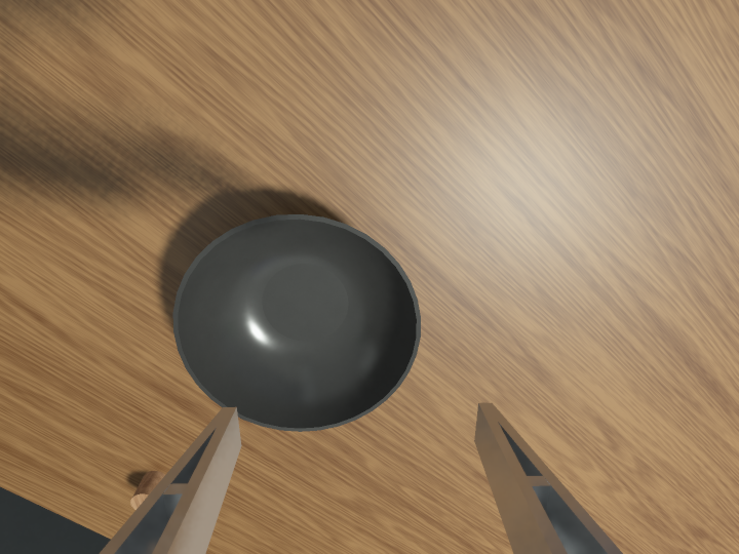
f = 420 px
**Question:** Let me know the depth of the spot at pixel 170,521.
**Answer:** 8.1 cm

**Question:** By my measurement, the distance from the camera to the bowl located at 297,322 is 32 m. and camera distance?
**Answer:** Roughly 32.1 cm. The 32 m figure must have the wrong number or unit.

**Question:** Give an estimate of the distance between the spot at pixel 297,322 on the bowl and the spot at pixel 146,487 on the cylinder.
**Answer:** 19.8 cm

